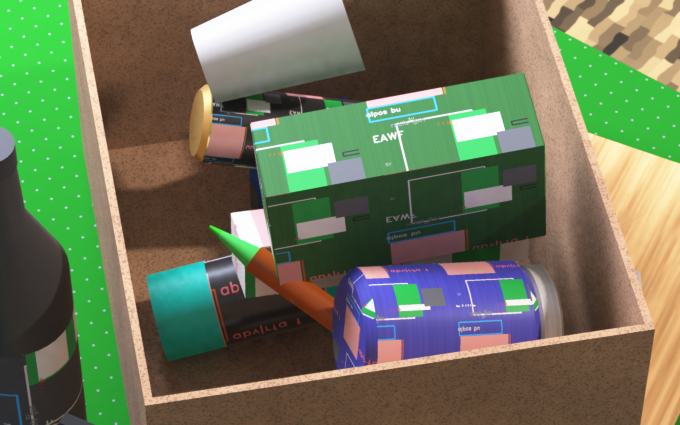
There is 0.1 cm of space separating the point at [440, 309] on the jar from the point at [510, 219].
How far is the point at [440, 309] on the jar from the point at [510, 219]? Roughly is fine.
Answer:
About 0.1 meters, going by the photo. Is 0.1 cm a typo?
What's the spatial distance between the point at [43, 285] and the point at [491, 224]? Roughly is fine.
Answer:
approx. 0.3 meters
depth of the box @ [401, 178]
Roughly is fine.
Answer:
approx. 1.6 meters
